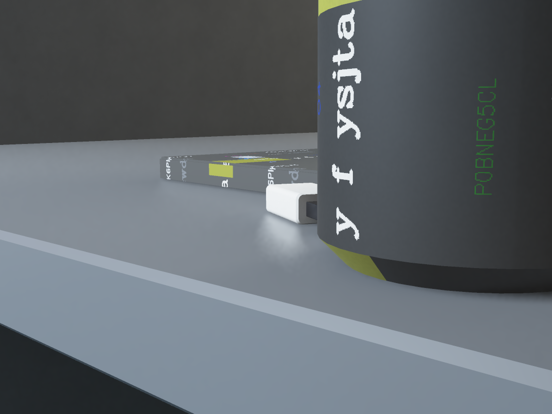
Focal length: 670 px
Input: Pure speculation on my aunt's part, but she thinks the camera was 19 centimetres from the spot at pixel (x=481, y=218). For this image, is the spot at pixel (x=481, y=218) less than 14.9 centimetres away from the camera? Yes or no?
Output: yes
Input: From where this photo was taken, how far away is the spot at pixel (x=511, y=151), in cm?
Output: approx. 11.3 centimetres
